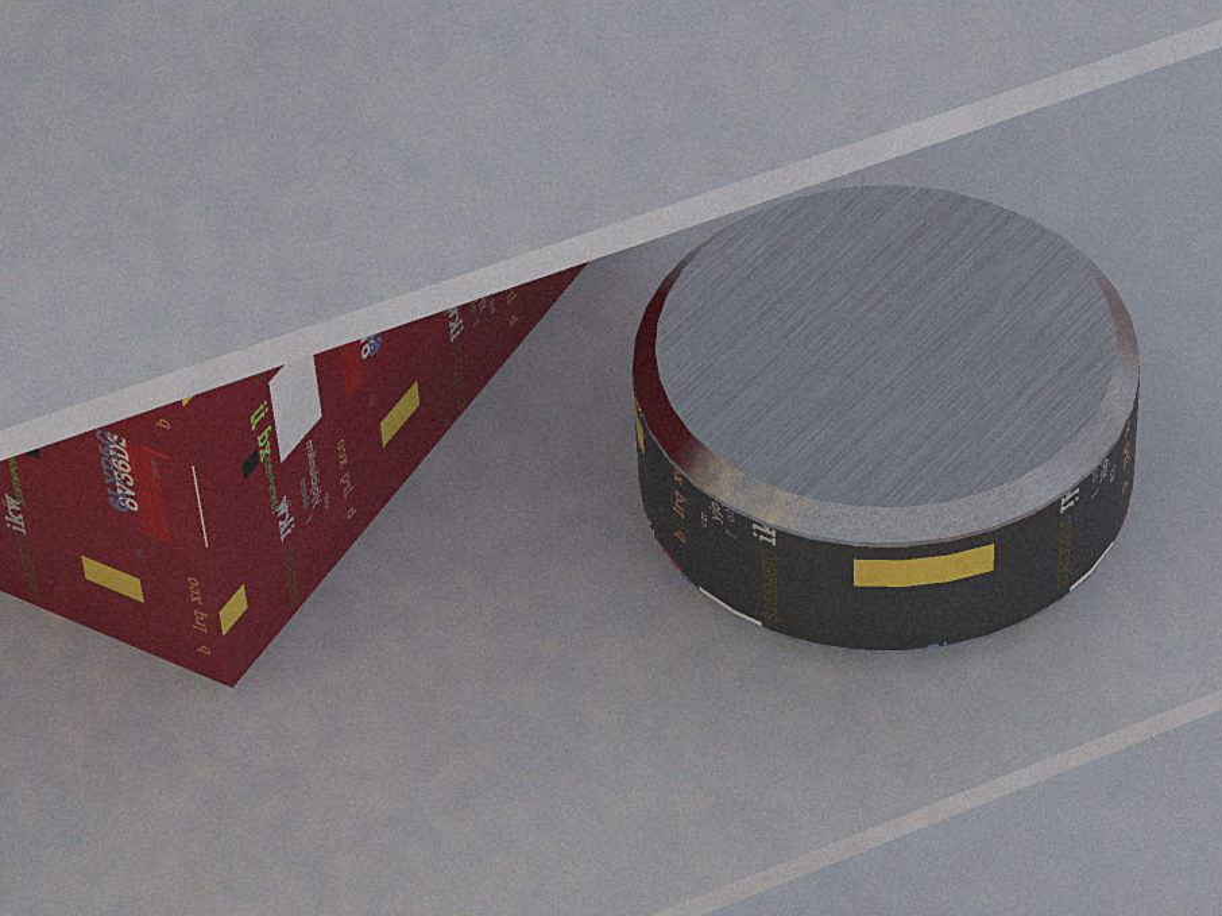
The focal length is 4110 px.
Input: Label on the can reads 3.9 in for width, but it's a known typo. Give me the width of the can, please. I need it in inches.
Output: 3.3 in or so.
